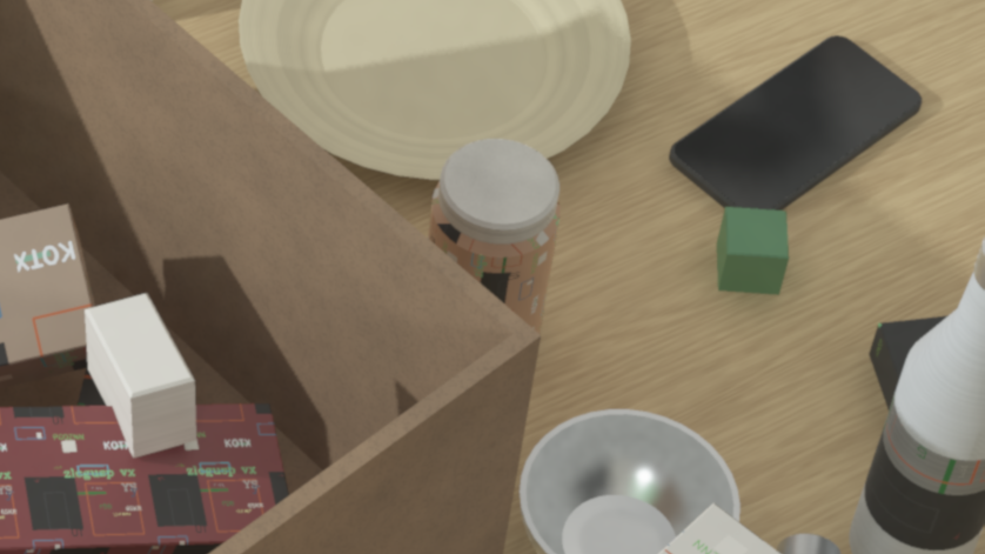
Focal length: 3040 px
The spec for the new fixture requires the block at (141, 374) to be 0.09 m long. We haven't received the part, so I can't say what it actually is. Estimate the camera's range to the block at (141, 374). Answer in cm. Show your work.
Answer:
Physical size ≈ 7.0 cm
Endpoints: (105, 304), (177, 444)
Size in pixels = sqrt((177 - 105)^2 + (444 - 304)^2) = 157 px
Distance from the camera = focal length * physical size / size in pixels = 3040 * 7.0 / 157 = 135.5 cm
